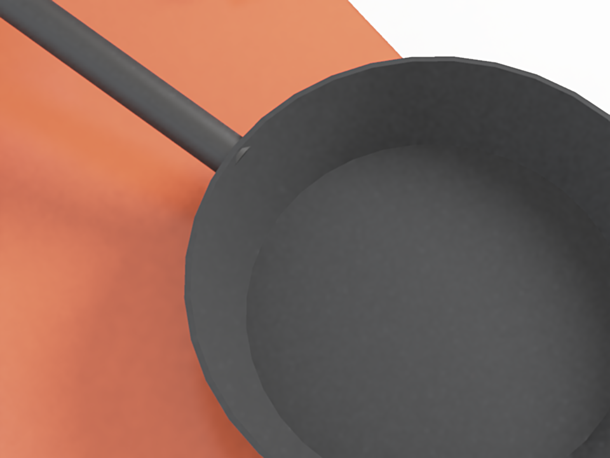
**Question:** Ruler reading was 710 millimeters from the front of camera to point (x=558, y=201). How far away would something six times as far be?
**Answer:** It works out to 4260 millimeters.

